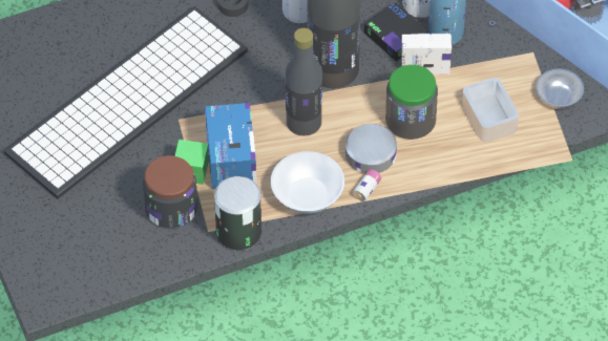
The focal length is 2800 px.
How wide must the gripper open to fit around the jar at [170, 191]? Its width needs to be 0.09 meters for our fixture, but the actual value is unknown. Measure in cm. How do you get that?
Depth: about 448.5 cm
Edges: (144, 191), (196, 191)
Apparent span = 196 - 144 = 52 px
Actual span = depth * apparent span / focal length = 448.5 * 52 / 2800 = 8.3 cm
